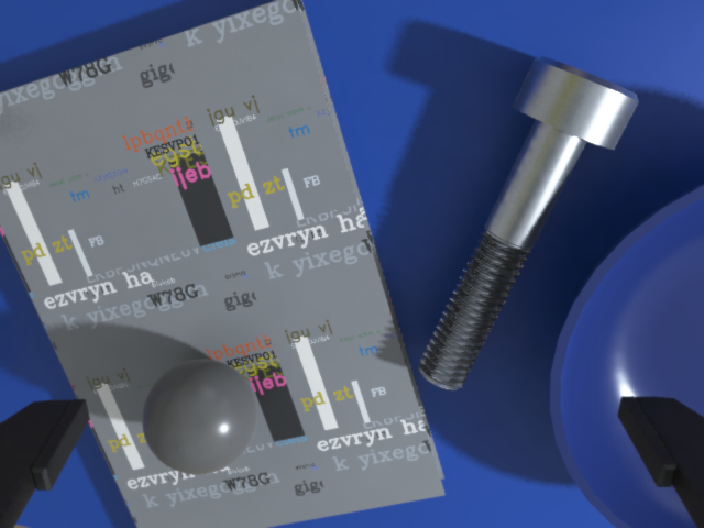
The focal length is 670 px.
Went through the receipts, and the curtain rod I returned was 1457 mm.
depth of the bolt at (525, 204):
190 mm.
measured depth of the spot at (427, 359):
214 mm.
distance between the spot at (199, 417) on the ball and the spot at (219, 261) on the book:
50 mm.
